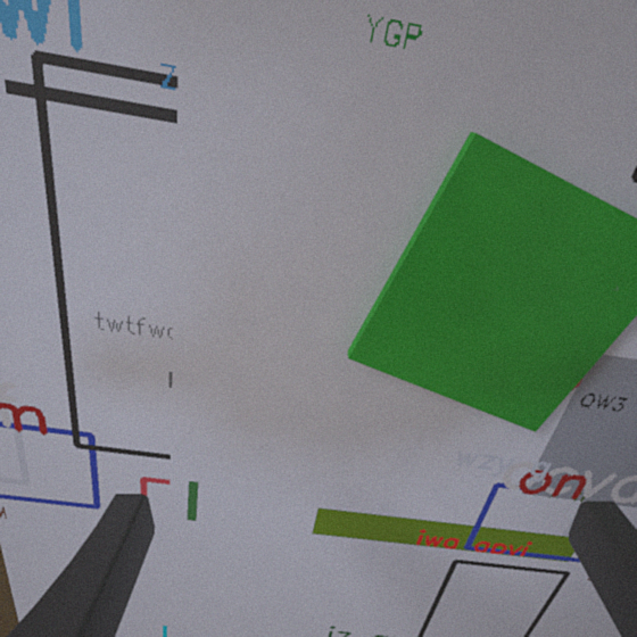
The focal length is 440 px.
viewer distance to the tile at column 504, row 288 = 12.7 centimeters
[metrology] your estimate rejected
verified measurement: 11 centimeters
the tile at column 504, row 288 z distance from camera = 11 centimeters
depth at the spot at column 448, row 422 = 13.4 centimeters
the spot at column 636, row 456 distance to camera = 14 centimeters
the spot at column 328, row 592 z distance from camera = 17.2 centimeters
